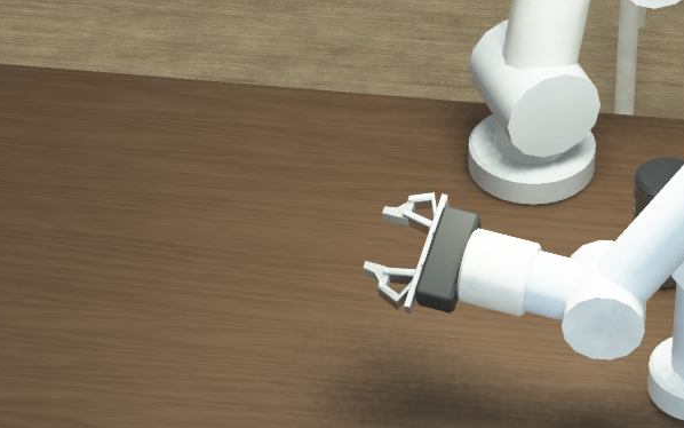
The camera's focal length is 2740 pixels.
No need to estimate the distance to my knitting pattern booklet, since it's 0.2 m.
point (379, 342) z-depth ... 2.7 m
